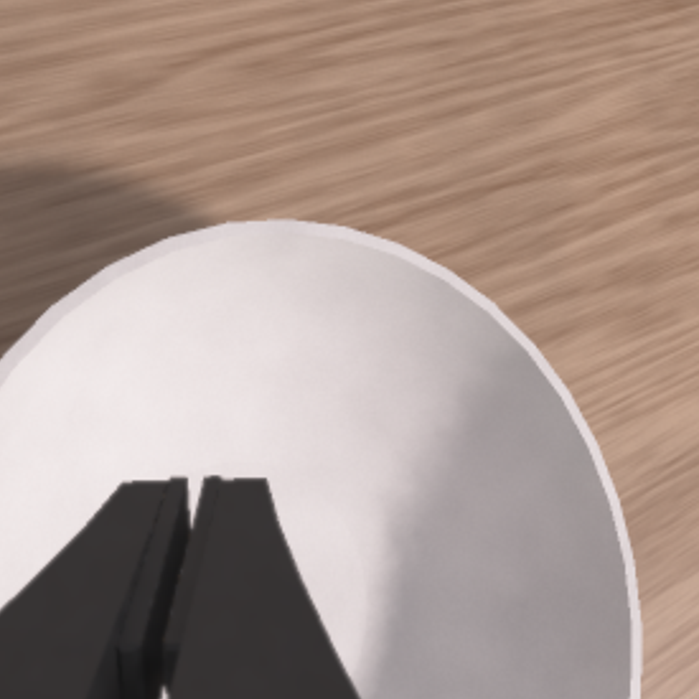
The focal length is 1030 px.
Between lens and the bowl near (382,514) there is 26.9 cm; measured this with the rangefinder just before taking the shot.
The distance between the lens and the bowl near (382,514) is 26.9 cm.
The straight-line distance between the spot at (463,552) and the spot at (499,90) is 14.6 cm.
